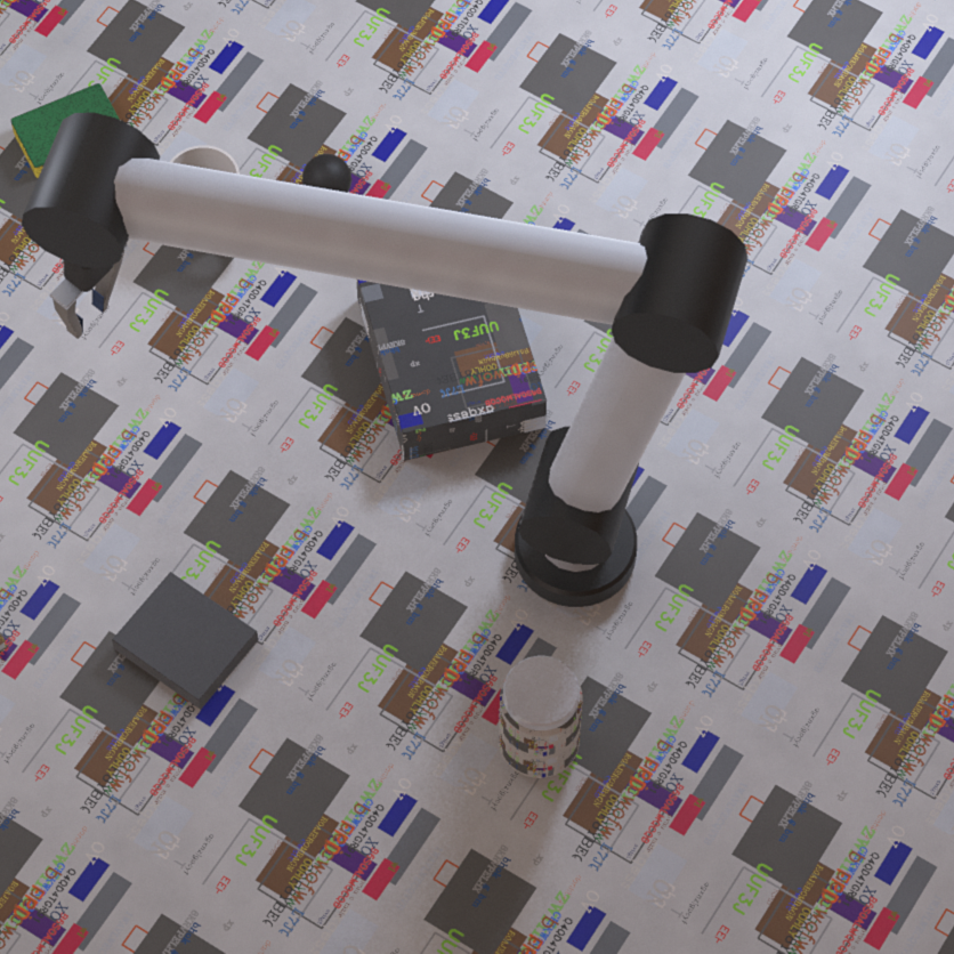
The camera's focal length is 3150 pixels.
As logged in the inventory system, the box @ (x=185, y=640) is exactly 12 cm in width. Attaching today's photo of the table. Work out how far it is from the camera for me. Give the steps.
Real span: about 12.0 cm (from the question)
Edge pixels: (139, 608), (231, 672)
Apparent span = sqrt((231 - 139)^2 + (672 - 608)^2) = 112 px
Distance from the camera = focal length * real span / apparent span = 3150 * 12.0 / 112 = 337.5 cm
